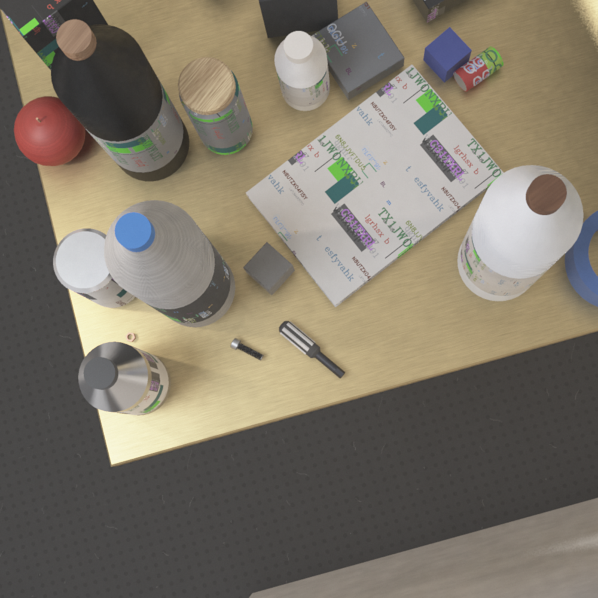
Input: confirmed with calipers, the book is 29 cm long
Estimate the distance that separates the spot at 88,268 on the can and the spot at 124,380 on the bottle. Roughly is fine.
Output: 15 cm.
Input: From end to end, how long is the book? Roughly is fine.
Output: 29 cm.
